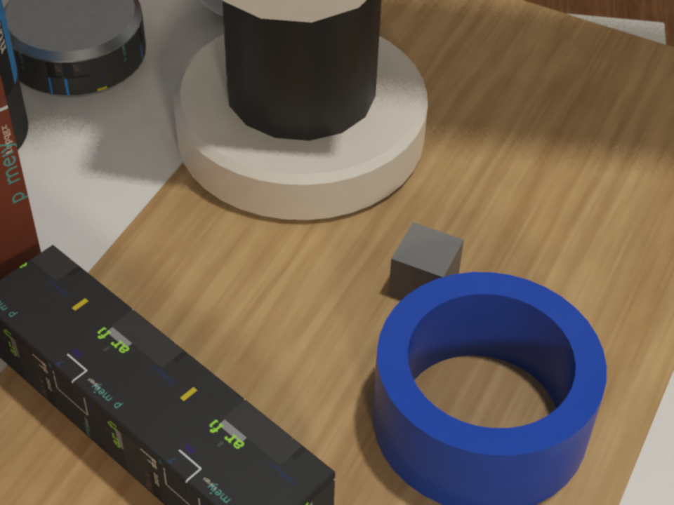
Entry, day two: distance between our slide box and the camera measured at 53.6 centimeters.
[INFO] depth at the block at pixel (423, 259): 62.8 centimeters
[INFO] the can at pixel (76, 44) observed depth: 72.7 centimeters
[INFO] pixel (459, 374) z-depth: 61.5 centimeters
